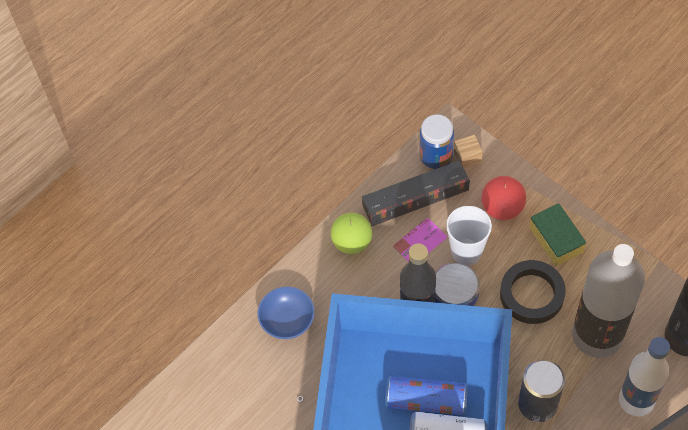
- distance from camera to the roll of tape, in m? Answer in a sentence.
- Seen from the camera, the roll of tape lies at a depth of 2.31 m.
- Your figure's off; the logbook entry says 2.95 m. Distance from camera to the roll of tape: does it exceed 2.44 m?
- yep
